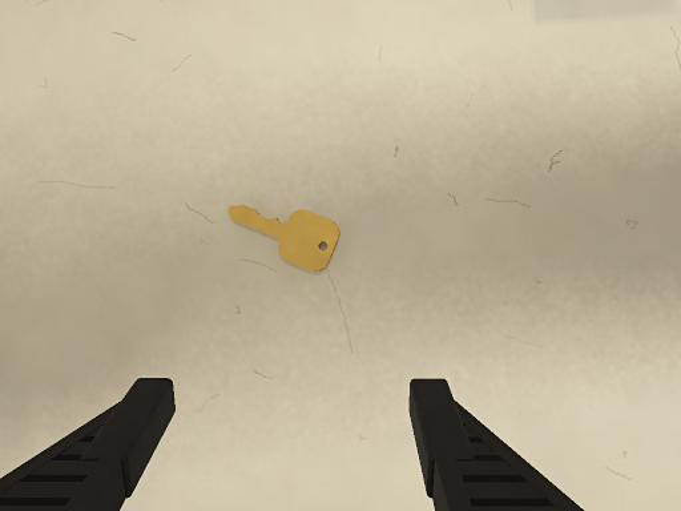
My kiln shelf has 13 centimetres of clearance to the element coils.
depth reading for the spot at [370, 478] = 23 centimetres.
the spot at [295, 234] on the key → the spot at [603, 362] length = 14 centimetres.
